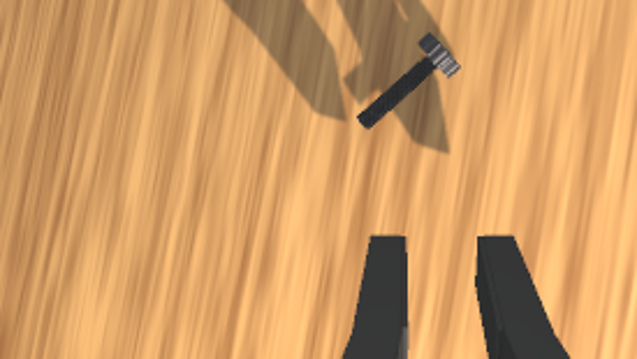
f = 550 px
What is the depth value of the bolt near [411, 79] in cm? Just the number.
15.9
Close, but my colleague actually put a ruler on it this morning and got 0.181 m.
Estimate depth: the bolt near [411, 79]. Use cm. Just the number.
18.1
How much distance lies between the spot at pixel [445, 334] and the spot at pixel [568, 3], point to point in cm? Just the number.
12
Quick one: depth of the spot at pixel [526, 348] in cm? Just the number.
11.8
